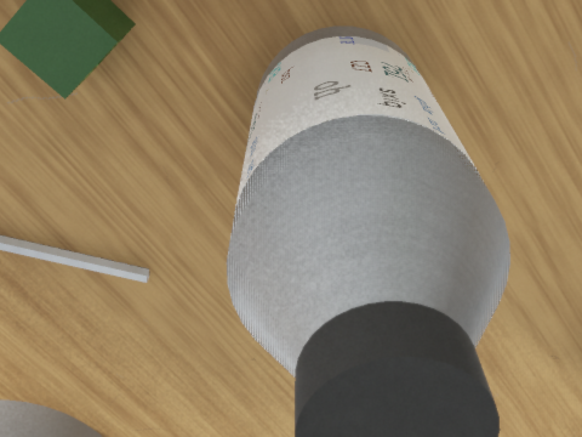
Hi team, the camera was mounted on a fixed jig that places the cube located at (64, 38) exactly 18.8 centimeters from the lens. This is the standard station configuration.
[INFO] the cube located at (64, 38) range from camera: 18.8 centimeters
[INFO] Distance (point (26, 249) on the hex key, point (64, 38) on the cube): 8.8 centimeters
